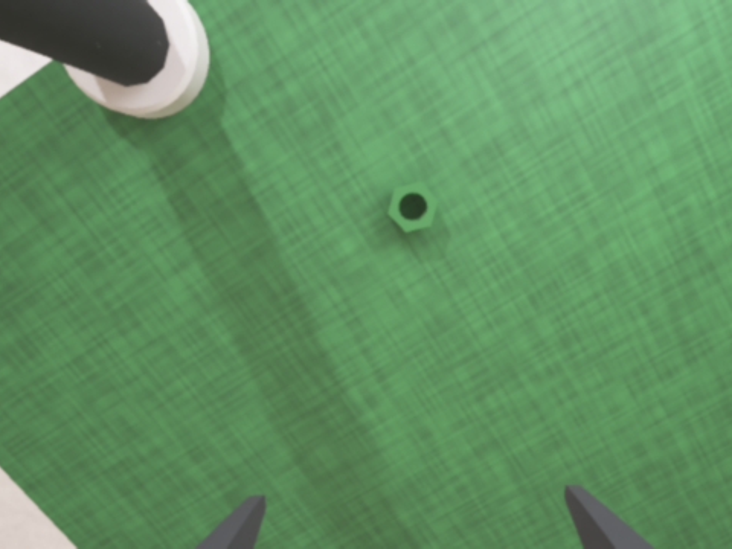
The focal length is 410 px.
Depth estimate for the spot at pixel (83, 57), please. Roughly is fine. The spot at pixel (83, 57) has a depth from the camera of 0.23 m.
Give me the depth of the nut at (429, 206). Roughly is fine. The nut at (429, 206) has a depth from the camera of 0.29 m.
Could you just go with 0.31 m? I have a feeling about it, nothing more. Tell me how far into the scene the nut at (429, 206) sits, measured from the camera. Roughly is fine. Relative to the camera, the nut at (429, 206) sits at a depth of 0.29 m.
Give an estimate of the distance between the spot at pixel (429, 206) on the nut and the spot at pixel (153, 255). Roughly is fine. The vector from the spot at pixel (429, 206) on the nut to the spot at pixel (153, 255) has a length of 0.21 m.
